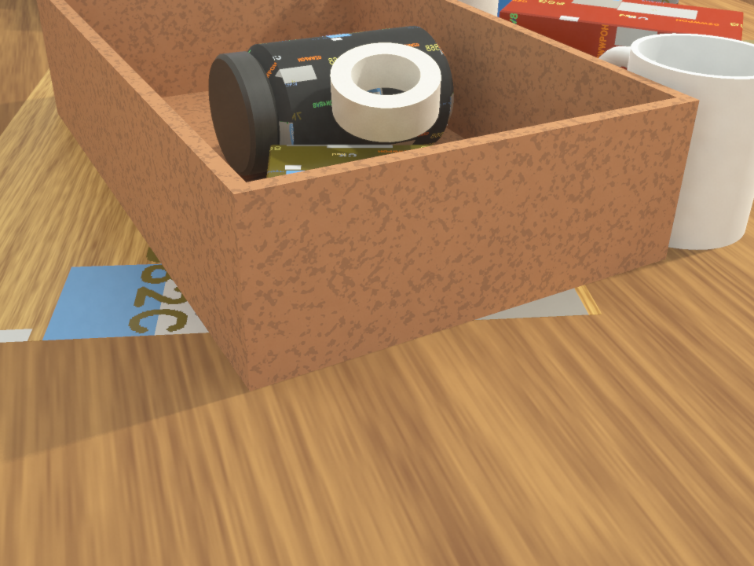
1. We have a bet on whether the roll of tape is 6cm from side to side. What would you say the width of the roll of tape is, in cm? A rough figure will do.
The span of the roll of tape from edge to edge is 5cm.
